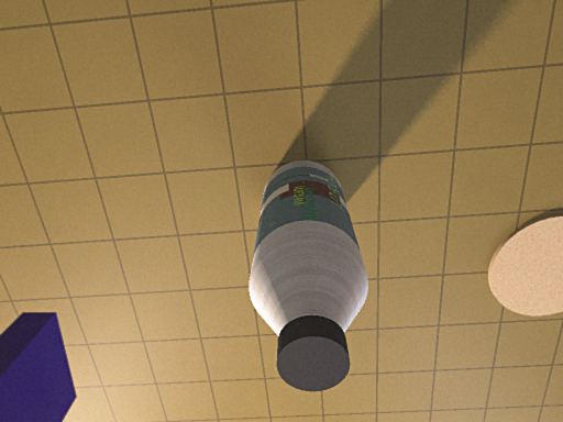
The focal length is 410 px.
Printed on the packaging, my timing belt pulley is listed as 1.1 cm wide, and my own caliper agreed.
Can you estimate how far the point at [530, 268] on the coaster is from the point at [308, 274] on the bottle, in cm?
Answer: Approximately 25.1 cm.
